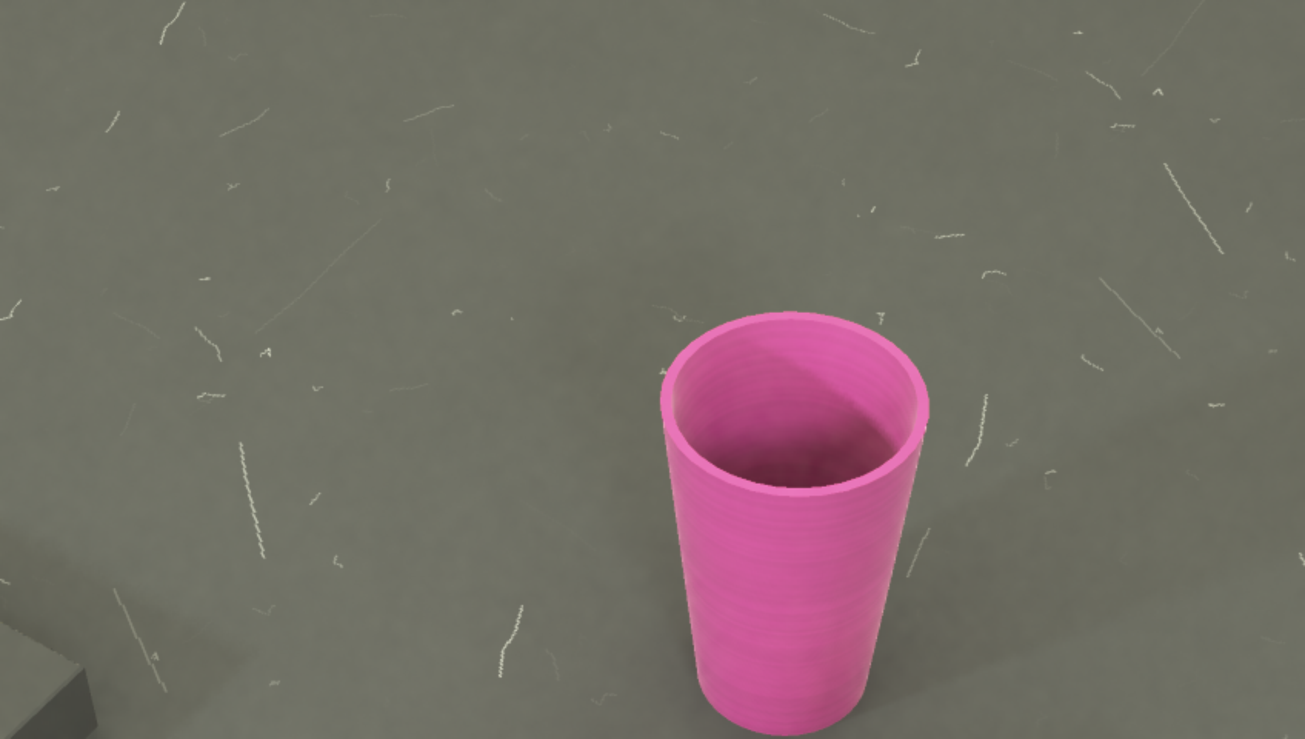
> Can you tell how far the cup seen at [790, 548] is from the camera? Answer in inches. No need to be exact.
Roughly 27in
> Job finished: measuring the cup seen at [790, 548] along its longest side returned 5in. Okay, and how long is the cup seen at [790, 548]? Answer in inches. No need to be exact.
5in
